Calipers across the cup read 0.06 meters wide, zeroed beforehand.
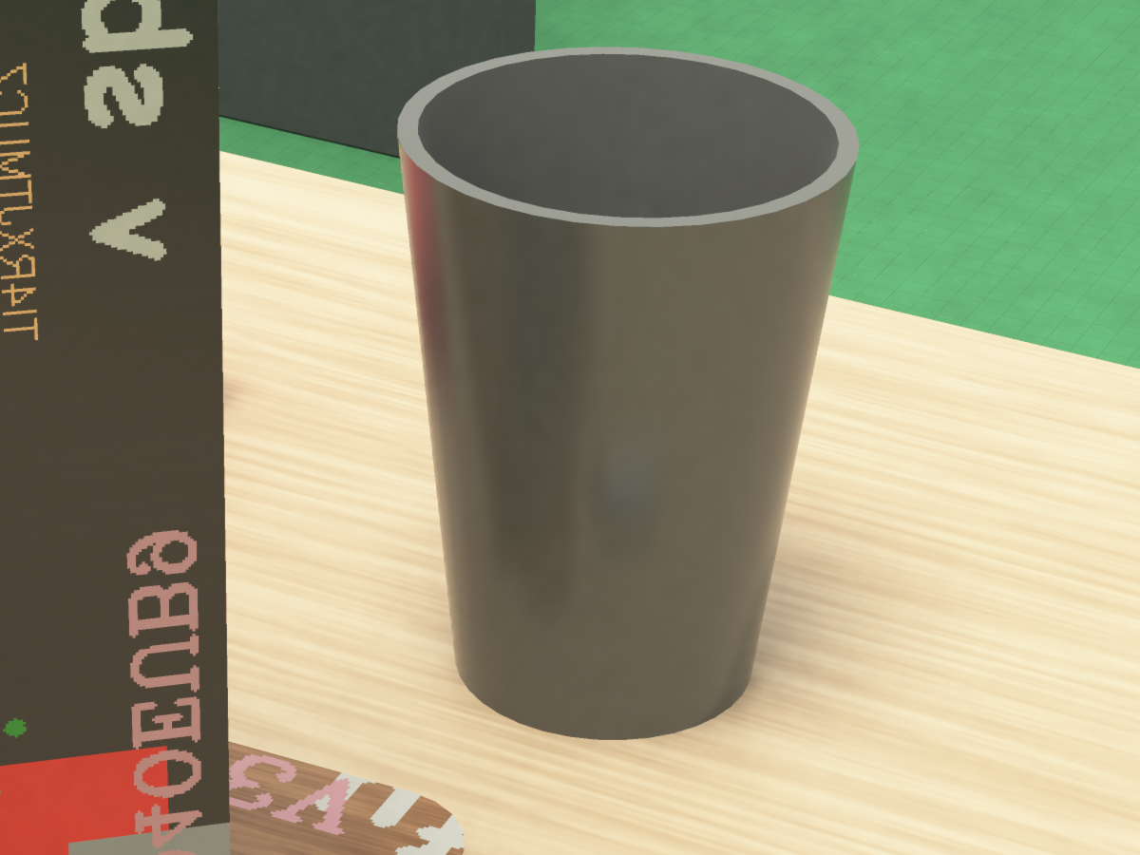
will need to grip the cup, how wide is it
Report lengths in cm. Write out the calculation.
True size = 6.0 cm (given)
There's nothing to calculate: the width is 6.0 cm.
